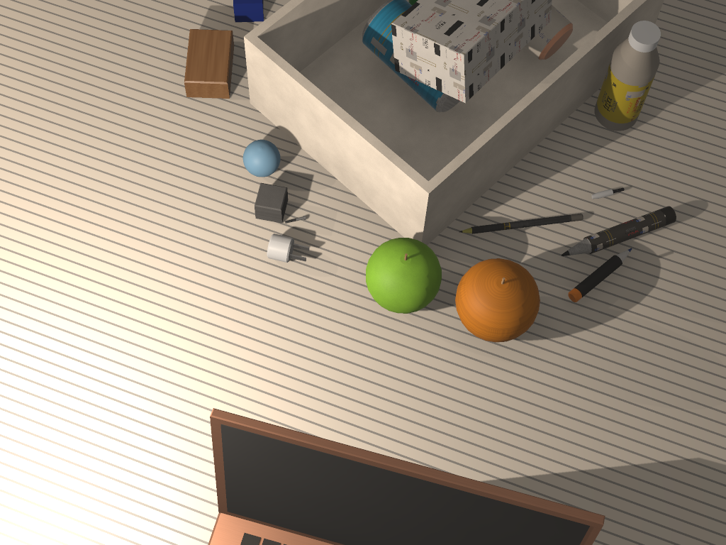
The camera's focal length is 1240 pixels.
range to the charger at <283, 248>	126.3 centimeters
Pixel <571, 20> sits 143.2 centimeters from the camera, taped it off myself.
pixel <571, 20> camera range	143.2 centimeters
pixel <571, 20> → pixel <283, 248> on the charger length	45.2 centimeters
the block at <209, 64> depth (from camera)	135.7 centimeters
